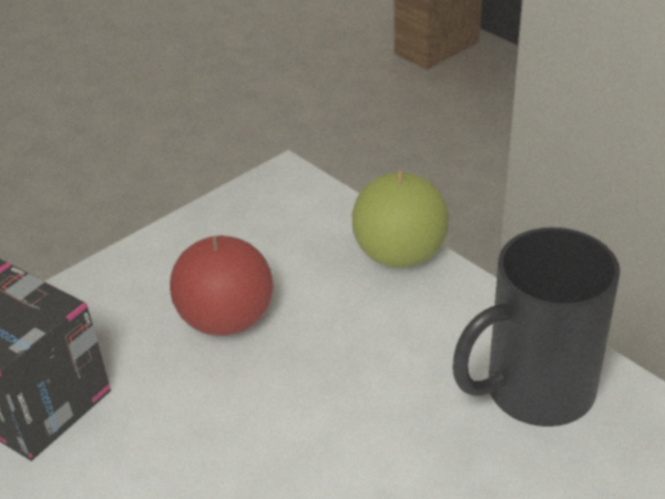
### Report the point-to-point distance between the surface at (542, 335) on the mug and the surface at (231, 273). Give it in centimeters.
21.3cm.

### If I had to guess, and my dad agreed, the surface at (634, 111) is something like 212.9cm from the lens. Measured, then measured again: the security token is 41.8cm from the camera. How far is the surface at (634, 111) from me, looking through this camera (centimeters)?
101.6cm.

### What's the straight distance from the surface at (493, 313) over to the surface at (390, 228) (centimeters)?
15cm.

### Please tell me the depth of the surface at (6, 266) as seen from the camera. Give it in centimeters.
67cm.

